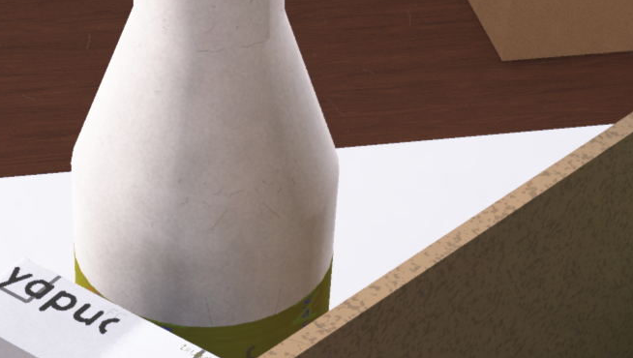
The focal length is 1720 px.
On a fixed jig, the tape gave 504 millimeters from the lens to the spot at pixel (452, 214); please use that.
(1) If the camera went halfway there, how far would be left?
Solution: 252 millimeters.
